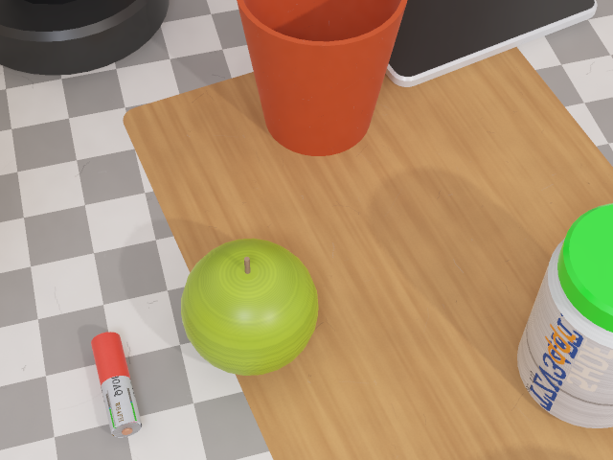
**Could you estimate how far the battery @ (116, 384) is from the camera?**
46.6 cm

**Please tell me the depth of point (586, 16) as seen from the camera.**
63.3 cm

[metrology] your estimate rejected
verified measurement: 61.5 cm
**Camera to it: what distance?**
61.5 cm

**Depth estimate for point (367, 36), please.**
47.2 cm

